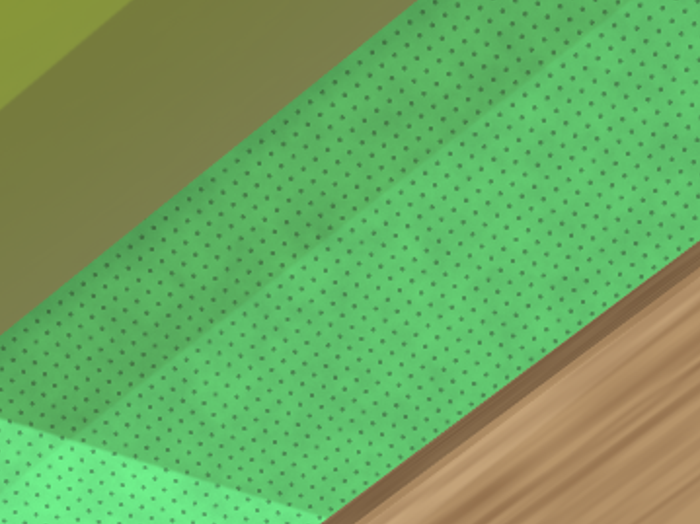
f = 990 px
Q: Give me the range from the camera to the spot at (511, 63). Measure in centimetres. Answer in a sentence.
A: The camera is 116.7 cm from the spot at (511, 63).
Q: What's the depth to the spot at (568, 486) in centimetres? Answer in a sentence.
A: That's 32.1 cm.
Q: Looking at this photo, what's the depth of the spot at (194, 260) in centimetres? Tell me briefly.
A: 122.7 cm or so.
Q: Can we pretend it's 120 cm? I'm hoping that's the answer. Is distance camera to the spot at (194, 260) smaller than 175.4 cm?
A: Yes.
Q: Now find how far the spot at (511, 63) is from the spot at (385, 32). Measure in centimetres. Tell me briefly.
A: approx 15.4 cm
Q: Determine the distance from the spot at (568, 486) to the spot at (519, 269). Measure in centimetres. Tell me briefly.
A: Approximately 89.3 cm.
